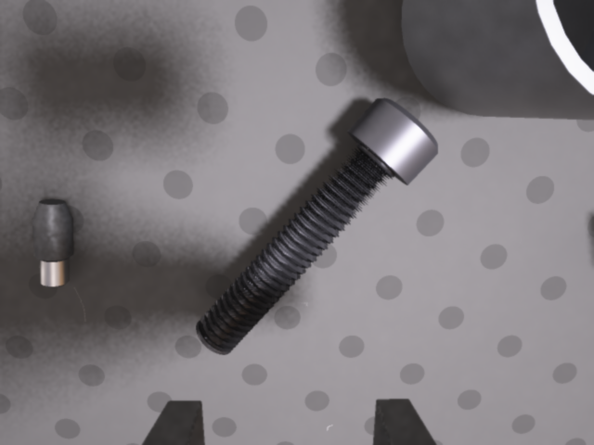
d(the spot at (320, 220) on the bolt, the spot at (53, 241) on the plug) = 10.7 cm
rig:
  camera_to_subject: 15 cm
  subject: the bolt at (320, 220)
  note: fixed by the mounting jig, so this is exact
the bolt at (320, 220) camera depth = 15 cm
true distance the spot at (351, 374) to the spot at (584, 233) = 12.7 cm
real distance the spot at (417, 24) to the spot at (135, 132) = 11.5 cm
